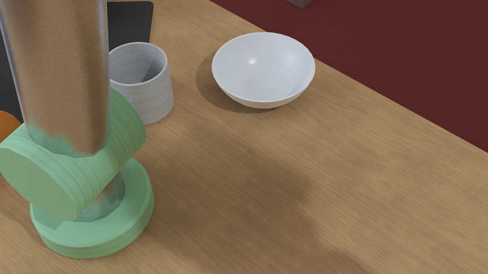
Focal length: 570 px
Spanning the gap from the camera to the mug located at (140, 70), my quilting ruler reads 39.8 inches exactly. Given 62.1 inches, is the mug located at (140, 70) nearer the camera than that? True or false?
true

